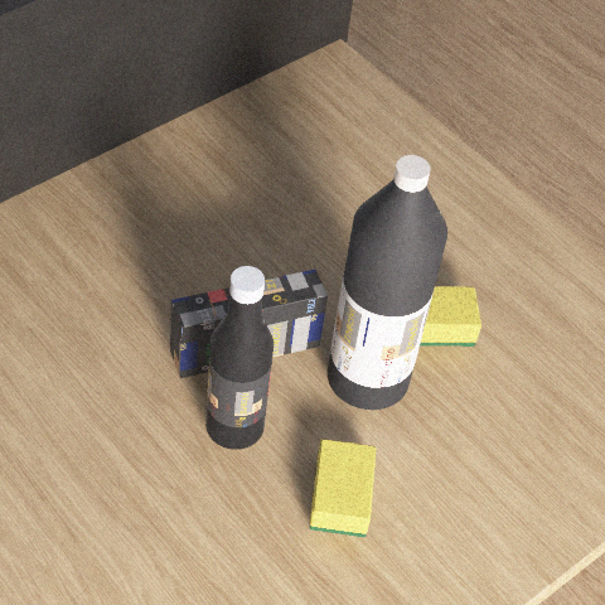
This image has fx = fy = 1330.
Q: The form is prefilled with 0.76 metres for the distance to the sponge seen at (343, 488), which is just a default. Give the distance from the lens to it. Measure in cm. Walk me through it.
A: True size ≈ 9.1 cm
Opposite edges: (338, 534), (348, 442)
Size in the image = sqrt((348 - 338)^2 + (534 - 442)^2) = 93 px
Distance = focal length * true size / size in the image = 1330 * 9.1 / 93 = 130.1 cm
